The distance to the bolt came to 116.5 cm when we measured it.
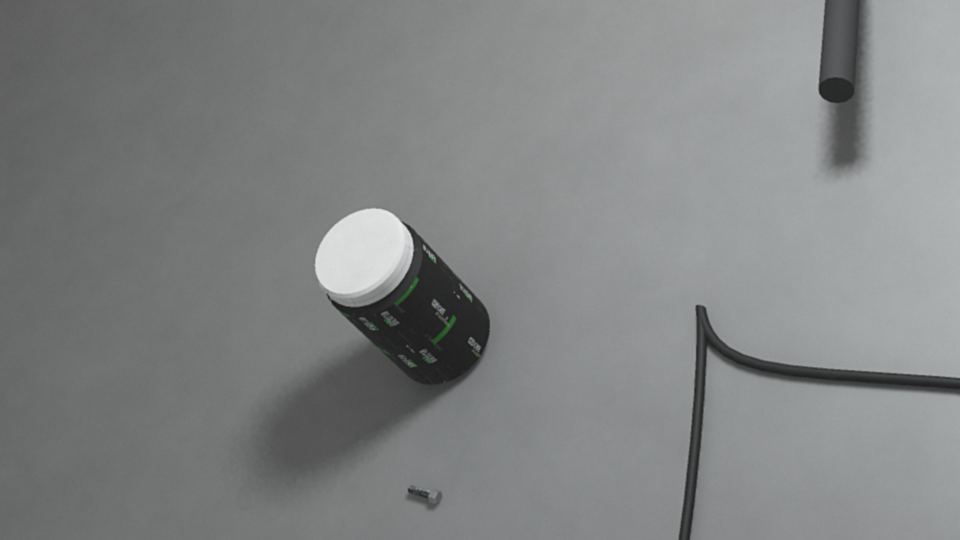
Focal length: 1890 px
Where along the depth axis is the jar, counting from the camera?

113 cm

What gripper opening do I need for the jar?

6.5 cm

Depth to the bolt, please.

116.5 cm

